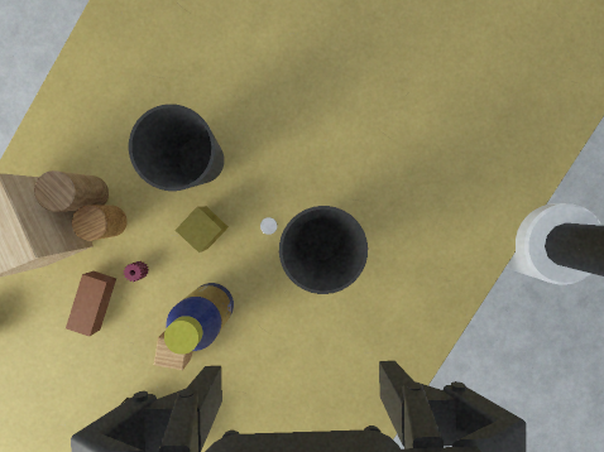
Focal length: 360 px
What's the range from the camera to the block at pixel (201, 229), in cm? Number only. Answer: 38.3
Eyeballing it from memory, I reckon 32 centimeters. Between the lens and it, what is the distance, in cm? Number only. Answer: 38.3
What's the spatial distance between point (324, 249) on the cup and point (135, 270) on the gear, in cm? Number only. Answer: 20.9
